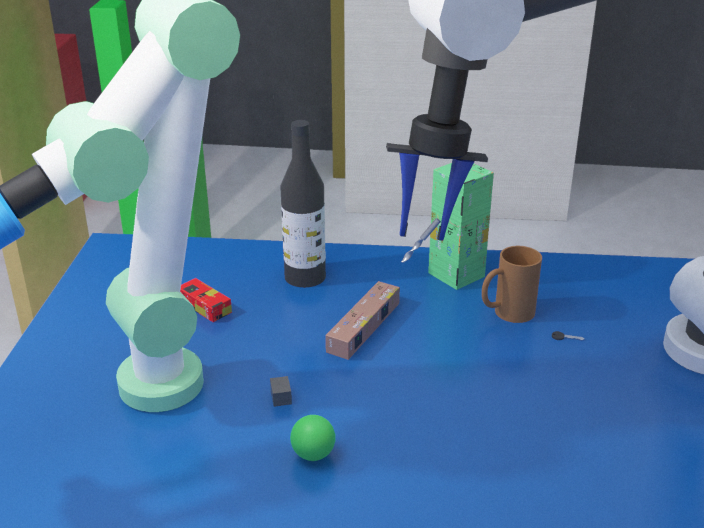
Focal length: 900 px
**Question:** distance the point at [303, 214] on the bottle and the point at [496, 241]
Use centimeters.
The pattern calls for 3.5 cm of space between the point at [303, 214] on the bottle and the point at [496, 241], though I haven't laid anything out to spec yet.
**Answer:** 194.3

